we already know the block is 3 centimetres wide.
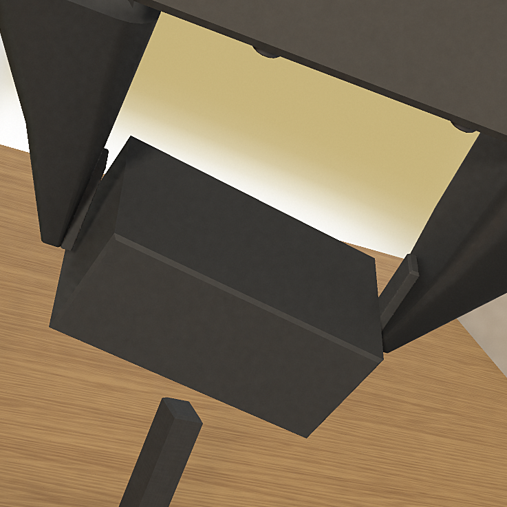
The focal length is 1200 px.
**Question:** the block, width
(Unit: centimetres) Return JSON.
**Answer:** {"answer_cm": 3}

